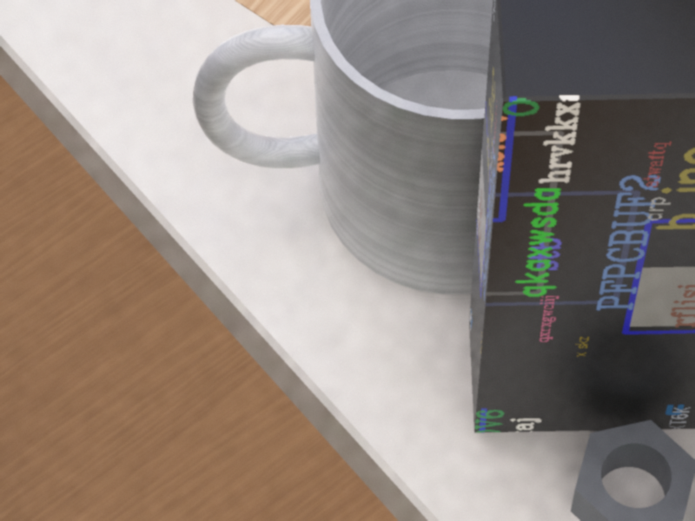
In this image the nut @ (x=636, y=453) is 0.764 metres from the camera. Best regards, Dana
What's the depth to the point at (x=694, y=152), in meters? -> 0.614 metres
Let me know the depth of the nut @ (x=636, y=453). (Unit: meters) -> 0.764 metres
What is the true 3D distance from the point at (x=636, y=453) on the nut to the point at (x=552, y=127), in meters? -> 0.201 metres
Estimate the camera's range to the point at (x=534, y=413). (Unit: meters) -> 0.767 metres
